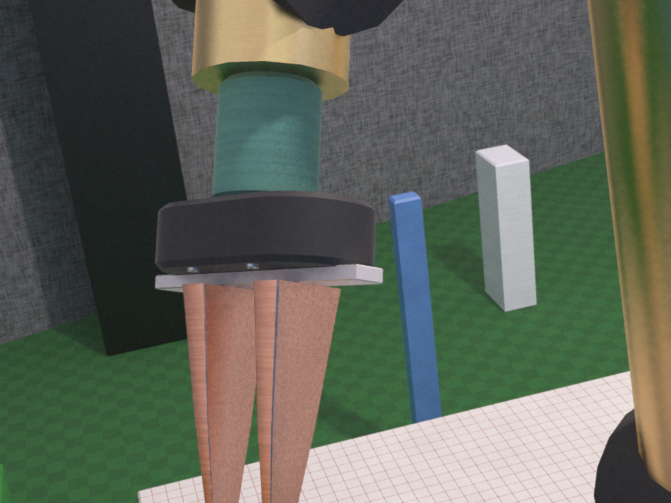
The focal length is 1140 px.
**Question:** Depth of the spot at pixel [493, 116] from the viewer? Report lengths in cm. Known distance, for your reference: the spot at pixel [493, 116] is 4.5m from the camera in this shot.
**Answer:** The range from the camera to the spot at pixel [493, 116] is 450 centimetres.

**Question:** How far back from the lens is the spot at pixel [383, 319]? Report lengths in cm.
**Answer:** The spot at pixel [383, 319] is at a depth of 363 centimetres.

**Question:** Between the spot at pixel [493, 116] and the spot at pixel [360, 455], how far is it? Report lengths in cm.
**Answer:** The segment joining the spot at pixel [360, 455] and the spot at pixel [493, 116] has a length of 338.9 centimetres.

